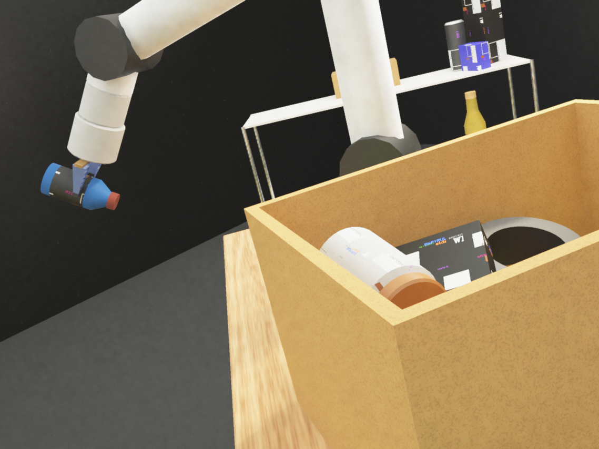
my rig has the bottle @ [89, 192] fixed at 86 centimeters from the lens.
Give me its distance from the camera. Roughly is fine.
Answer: 86 centimeters, going by the figure you gave.
